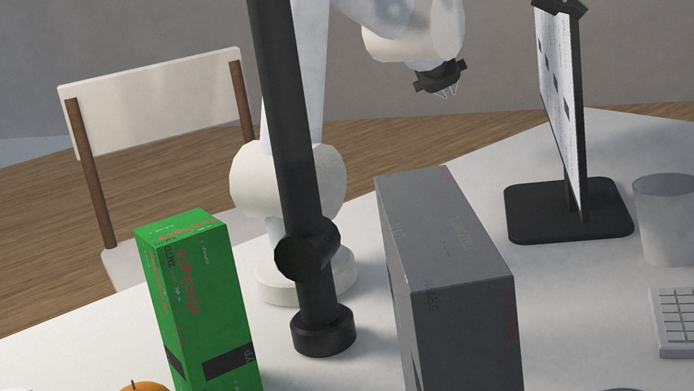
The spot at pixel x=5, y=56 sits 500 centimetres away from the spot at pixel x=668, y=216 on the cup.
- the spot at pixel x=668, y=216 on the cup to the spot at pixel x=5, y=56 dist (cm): 500
